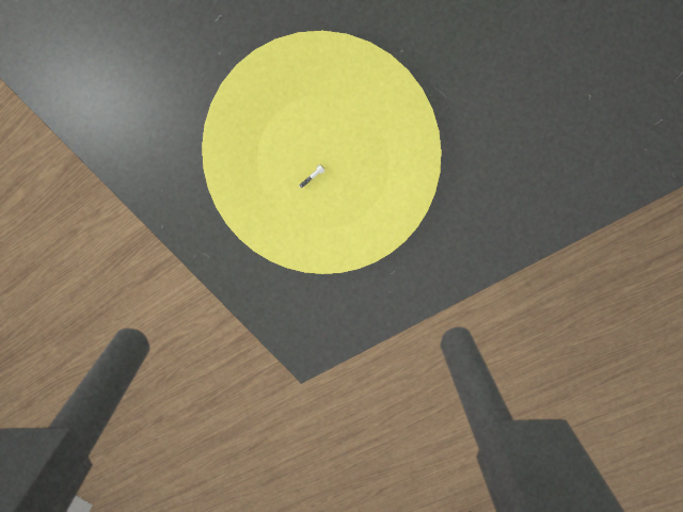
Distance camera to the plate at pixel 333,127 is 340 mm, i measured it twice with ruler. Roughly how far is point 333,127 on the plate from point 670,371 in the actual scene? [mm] 1797 mm.
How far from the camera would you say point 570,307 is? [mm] 1247 mm.
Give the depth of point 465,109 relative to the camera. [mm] 338 mm.
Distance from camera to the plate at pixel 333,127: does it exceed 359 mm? No.
